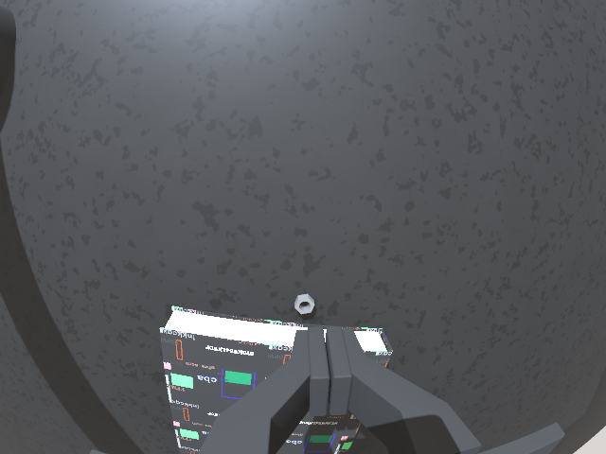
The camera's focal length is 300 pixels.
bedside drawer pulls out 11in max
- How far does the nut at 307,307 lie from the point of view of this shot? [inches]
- About 6.5in.
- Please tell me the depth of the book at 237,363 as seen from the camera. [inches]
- About 5.9in.
